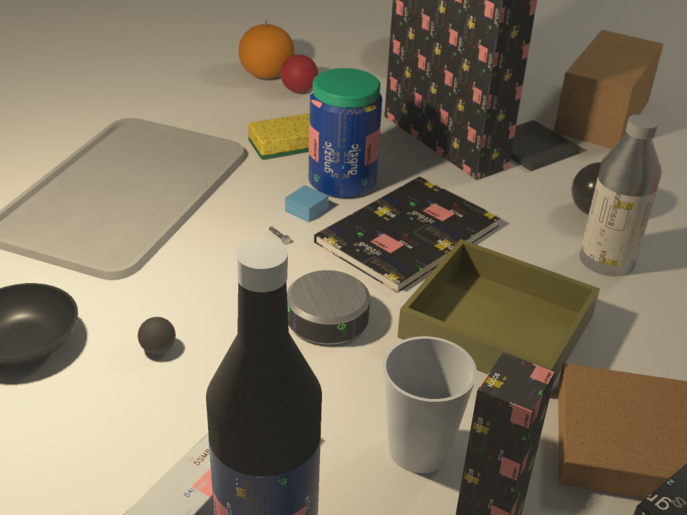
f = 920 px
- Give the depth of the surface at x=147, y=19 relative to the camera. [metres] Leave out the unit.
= 1.562
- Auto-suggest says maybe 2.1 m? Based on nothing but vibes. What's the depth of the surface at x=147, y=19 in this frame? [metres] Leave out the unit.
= 1.562
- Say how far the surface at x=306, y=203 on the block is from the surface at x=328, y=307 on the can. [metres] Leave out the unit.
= 0.212
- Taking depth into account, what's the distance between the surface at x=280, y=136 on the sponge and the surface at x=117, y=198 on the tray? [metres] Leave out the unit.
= 0.227
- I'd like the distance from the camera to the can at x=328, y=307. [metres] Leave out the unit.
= 0.914
